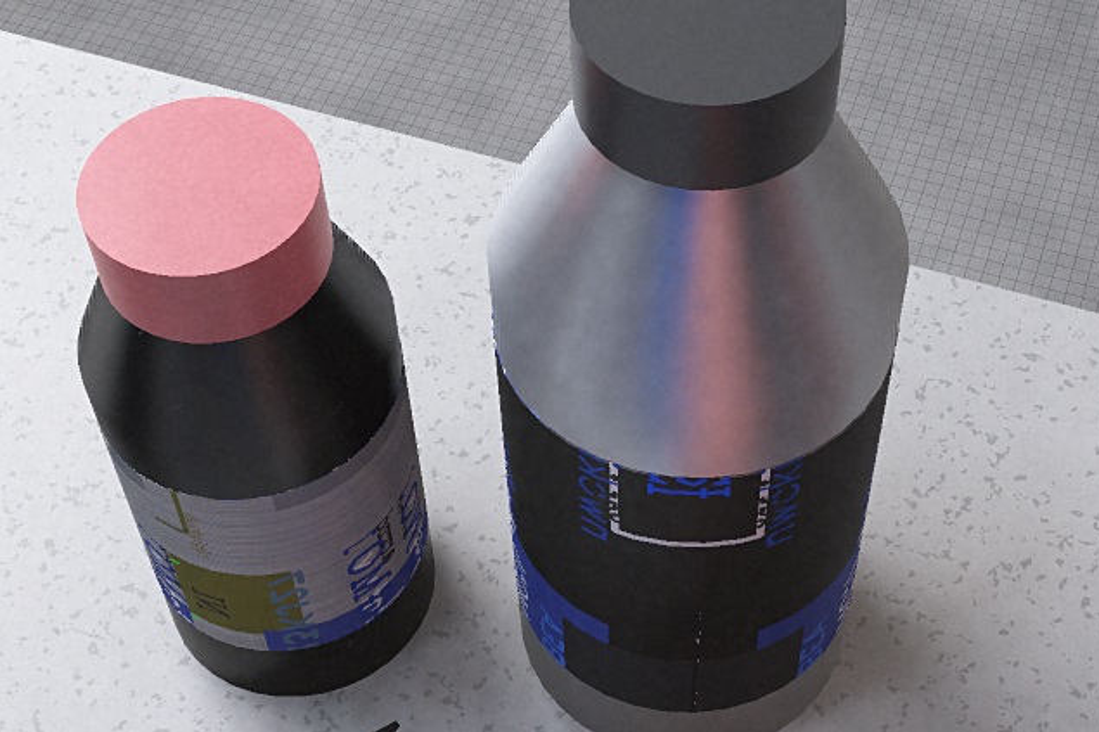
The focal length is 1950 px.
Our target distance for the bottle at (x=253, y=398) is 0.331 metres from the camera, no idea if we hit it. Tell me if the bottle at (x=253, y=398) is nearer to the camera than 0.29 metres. Yep.
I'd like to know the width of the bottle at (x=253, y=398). Approximately 0.041 metres.
